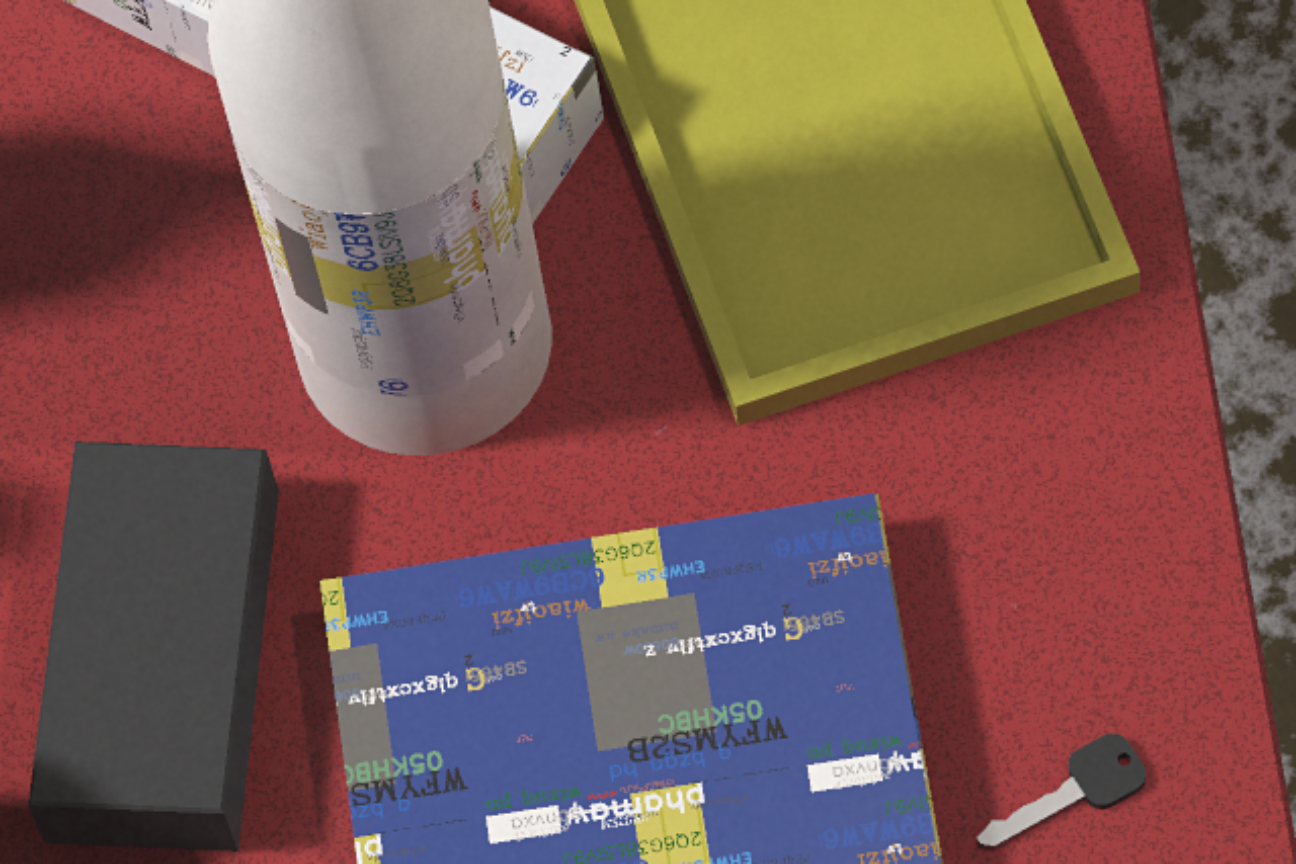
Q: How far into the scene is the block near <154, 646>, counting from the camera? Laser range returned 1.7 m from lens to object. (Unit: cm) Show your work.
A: Depth ≈ 170.0 cm (as stated)
No estimate is needed, so the answer is 170.0 cm.
